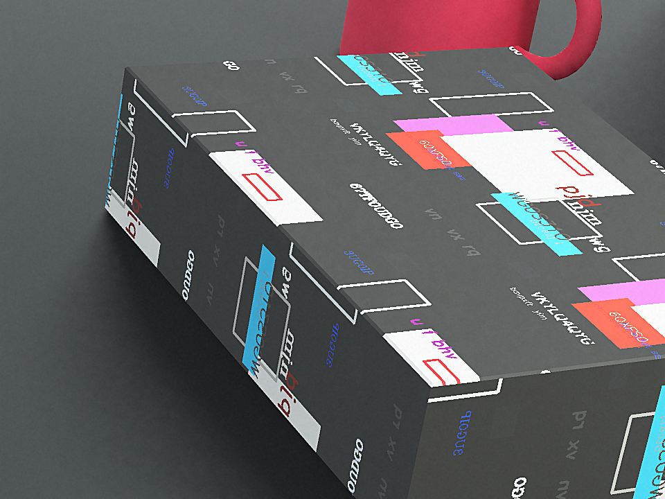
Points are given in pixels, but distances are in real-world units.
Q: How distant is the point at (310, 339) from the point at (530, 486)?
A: The point at (530, 486) and the point at (310, 339) are 82 mm apart.
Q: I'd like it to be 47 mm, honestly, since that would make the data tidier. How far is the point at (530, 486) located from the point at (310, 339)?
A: Taking depth into account, the point at (530, 486) and the point at (310, 339) are 82 mm apart.
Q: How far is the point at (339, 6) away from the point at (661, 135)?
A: A string stretched from the point at (339, 6) to the point at (661, 135) would measure 161 mm.
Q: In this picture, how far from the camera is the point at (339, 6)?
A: In camera coordinates, the point at (339, 6) has a depth of 1152 mm.
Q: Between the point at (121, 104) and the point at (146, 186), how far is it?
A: The vector from the point at (146, 186) to the point at (121, 104) has a length of 33 mm.
